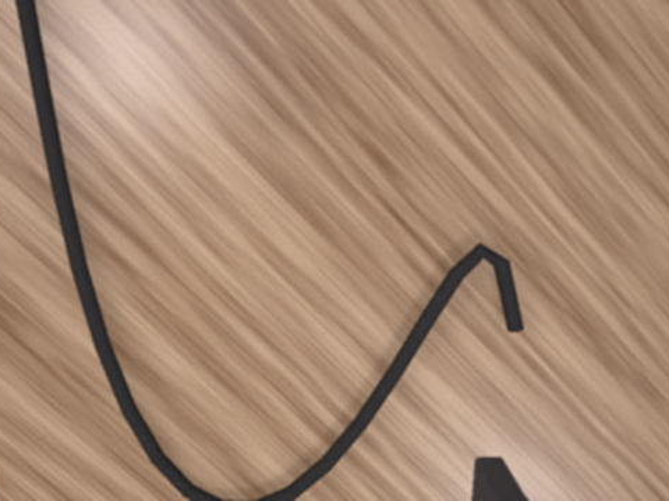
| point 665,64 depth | 14 cm. |
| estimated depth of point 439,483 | 16 cm. |
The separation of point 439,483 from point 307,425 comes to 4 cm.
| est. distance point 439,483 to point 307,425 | 4 cm. |
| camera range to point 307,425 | 15 cm. |
